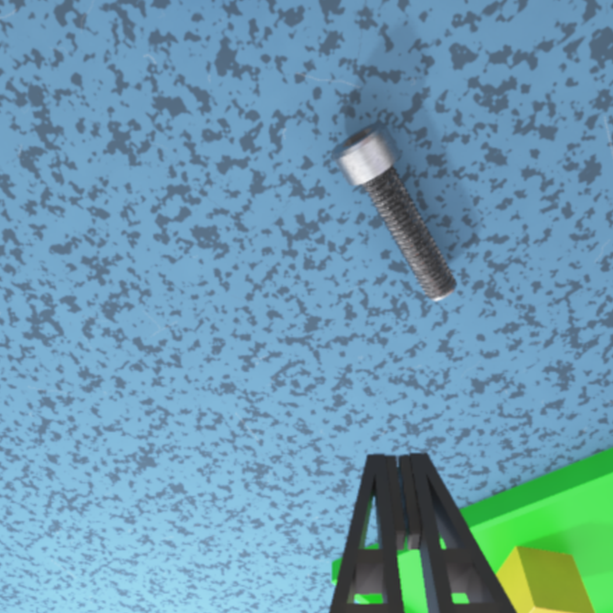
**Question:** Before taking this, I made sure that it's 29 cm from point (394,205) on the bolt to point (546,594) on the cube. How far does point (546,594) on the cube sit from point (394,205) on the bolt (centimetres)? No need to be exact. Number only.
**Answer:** 29

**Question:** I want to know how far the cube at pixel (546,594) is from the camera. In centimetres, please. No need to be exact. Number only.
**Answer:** 32

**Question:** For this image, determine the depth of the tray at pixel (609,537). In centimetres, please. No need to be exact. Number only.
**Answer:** 33

